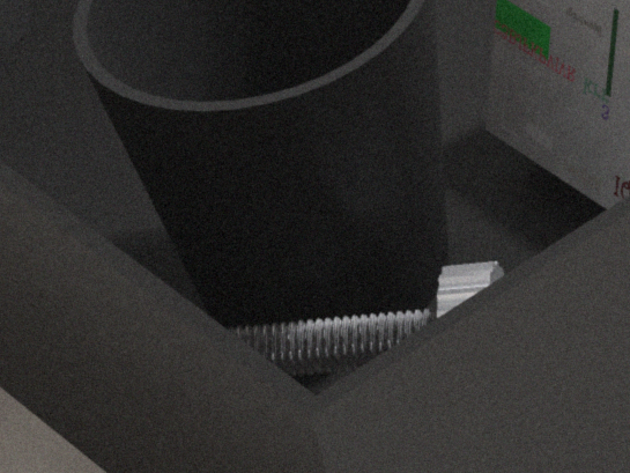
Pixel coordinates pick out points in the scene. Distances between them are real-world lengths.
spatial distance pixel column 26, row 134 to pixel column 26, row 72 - 2.4 cm
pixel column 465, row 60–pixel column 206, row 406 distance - 18 cm
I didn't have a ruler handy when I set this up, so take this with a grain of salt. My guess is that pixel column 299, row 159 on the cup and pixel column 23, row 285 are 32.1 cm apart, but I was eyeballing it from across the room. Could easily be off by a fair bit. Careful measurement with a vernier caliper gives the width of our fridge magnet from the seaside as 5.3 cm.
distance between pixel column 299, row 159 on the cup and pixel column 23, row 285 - 6.5 cm
